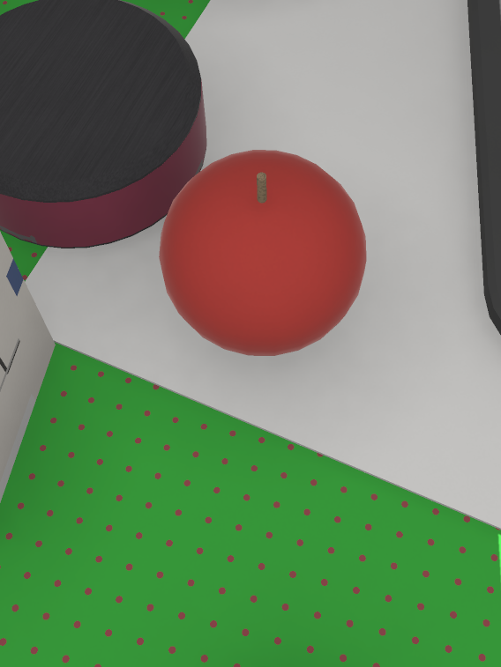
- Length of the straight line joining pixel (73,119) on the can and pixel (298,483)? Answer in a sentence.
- The straight-line distance between pixel (73,119) on the can and pixel (298,483) is 12.9 centimeters.
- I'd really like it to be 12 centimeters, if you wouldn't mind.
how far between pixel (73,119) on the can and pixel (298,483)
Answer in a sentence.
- Measured point to point, pixel (73,119) on the can and pixel (298,483) are 12.9 centimeters apart.
